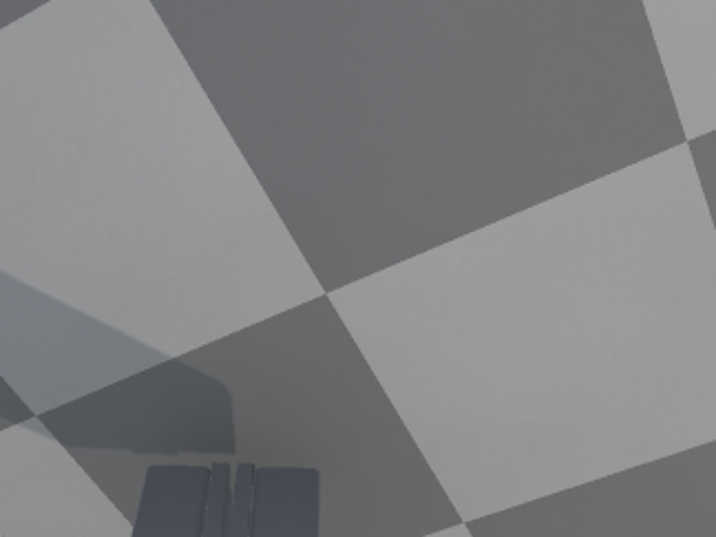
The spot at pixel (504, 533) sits 131 mm from the camera.
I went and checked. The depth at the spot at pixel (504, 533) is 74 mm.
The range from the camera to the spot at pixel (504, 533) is 74 mm.
